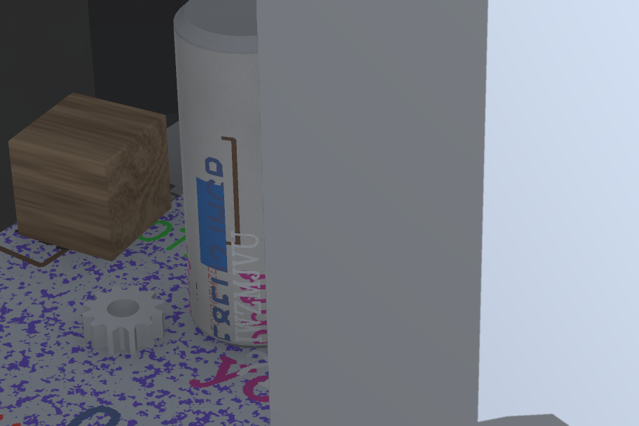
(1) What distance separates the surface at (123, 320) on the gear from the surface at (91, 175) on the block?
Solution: 2.7 inches
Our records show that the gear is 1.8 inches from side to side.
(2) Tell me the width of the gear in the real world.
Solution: 1.8 inches
